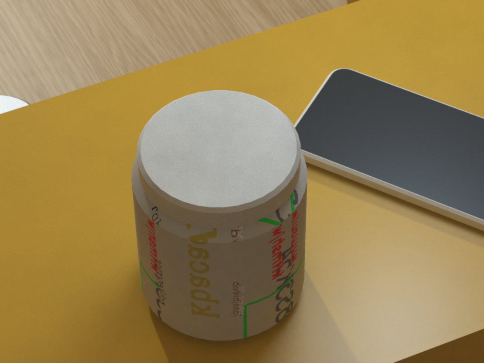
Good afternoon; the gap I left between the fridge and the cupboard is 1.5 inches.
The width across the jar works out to 3.3 inches.
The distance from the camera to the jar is 31.7 inches.
